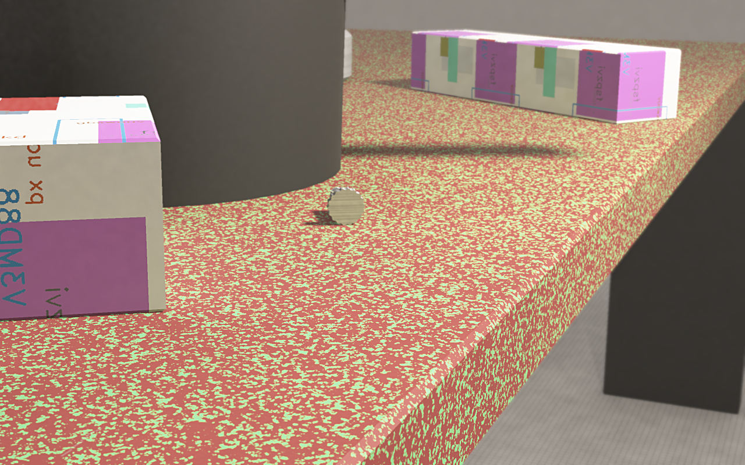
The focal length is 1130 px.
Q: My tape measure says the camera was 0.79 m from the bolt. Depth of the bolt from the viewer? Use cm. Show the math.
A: Depth ≈ 79.0 cm (from the question)
There's nothing to calculate: the depth is 79.0 cm.
